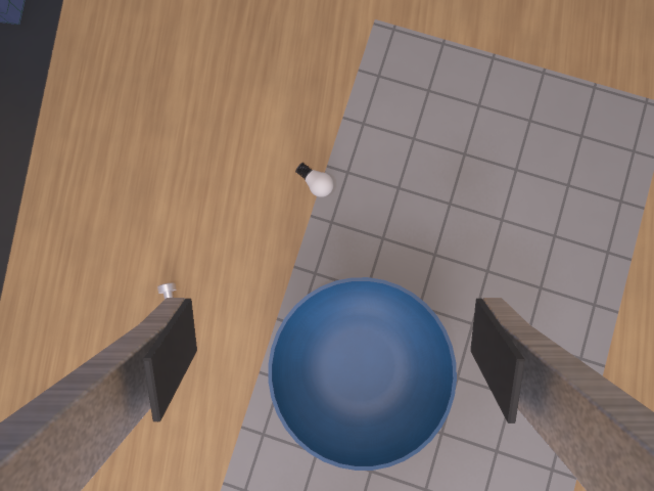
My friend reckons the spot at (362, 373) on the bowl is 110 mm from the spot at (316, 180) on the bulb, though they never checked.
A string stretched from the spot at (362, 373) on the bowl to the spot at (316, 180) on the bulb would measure 173 mm.
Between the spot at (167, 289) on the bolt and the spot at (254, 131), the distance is 164 mm.
